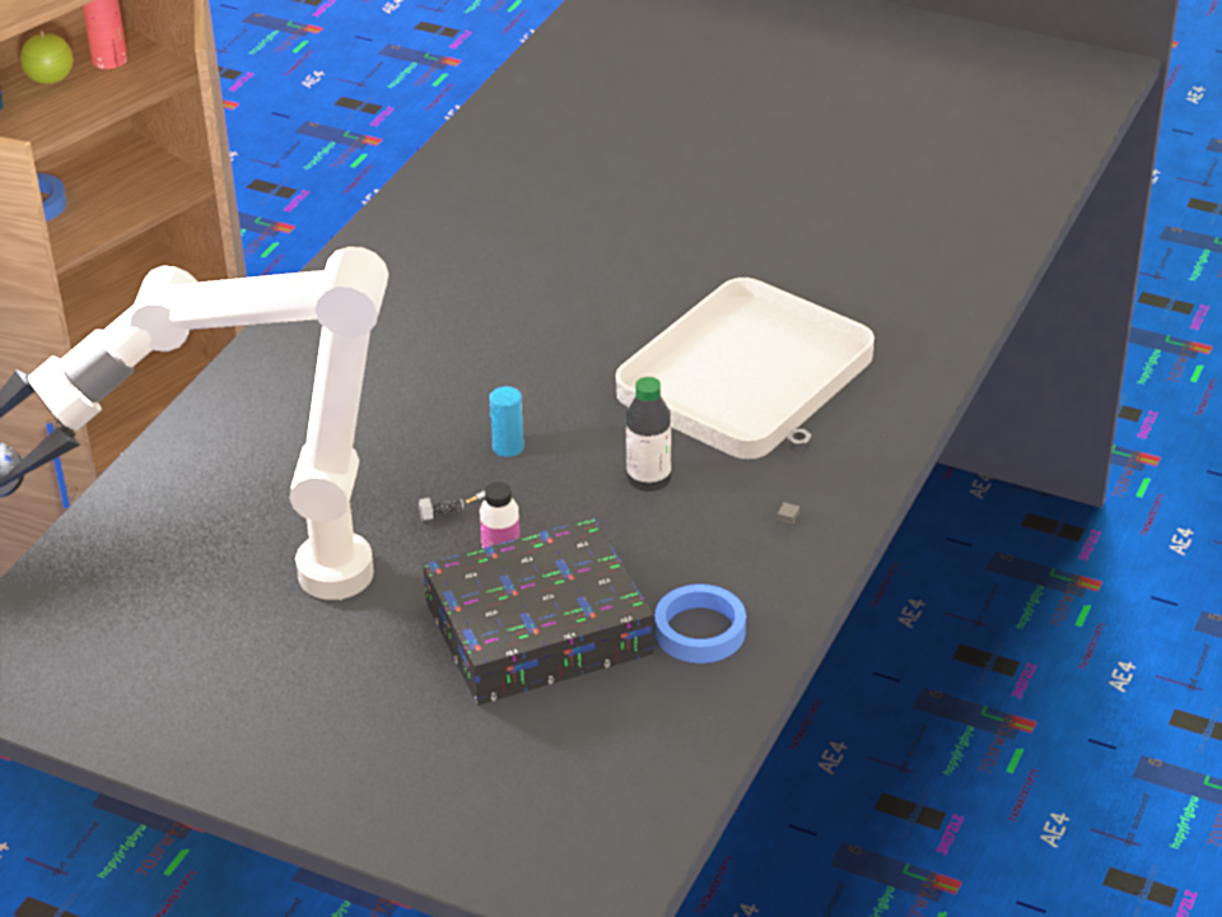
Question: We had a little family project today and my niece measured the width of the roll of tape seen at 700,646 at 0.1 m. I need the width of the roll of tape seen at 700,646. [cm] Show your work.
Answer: Physical span = 10.0 cm (given)
No estimate is needed, so the answer is 10.0 cm.
